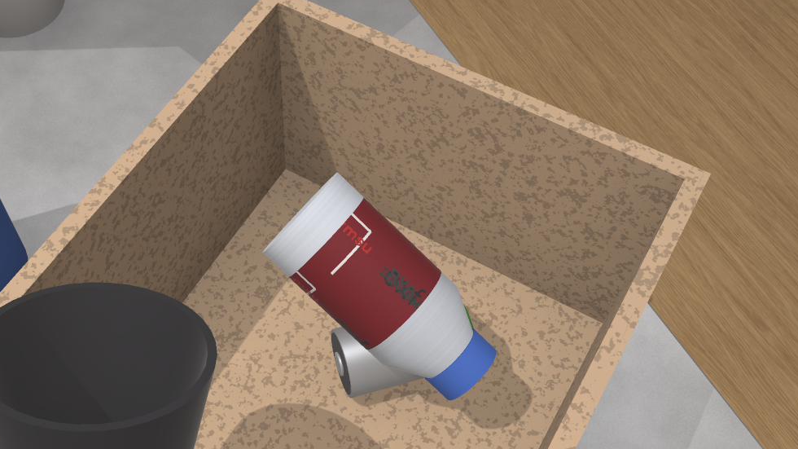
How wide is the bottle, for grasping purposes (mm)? About 44 mm.
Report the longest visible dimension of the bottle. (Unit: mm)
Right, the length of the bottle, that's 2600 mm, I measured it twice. About 103 mm, going by the photo. Is 2600 mm a typo?
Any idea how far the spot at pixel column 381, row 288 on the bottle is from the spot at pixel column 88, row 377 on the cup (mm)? About 119 mm.
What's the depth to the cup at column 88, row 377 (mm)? About 331 mm.
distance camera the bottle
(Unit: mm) About 372 mm.
